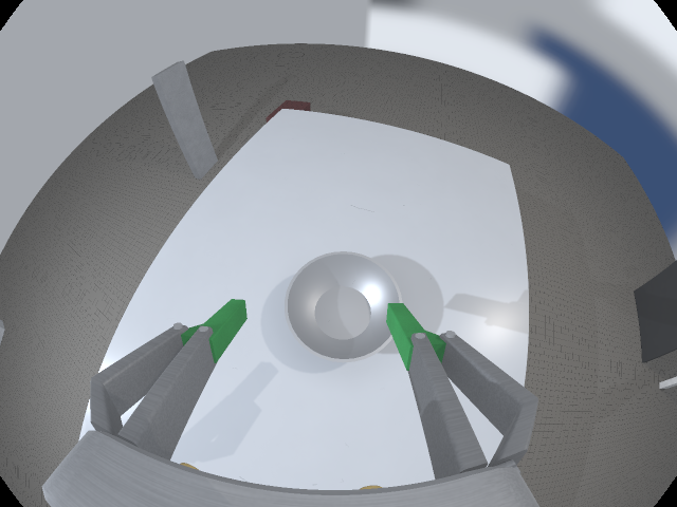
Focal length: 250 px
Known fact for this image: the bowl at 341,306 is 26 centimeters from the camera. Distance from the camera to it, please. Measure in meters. 0.26 m
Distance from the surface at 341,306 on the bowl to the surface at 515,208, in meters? 0.336 m
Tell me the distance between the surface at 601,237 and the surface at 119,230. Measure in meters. 3.666 m
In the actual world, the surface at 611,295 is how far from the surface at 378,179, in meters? 2.043 m
